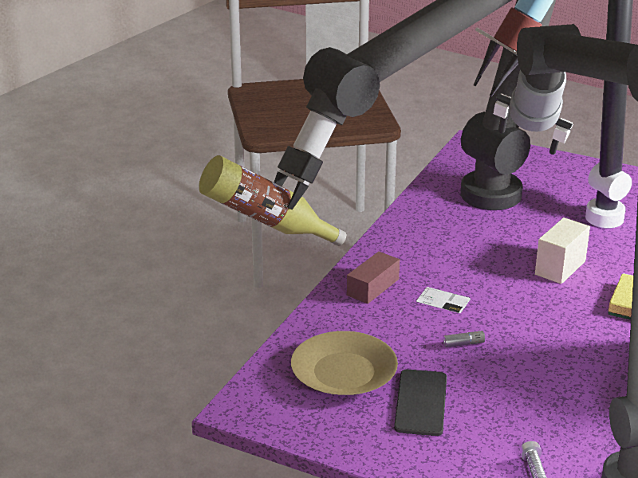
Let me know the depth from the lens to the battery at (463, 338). 2.07 m
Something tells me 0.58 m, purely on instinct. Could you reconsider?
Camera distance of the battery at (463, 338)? 2.07 m
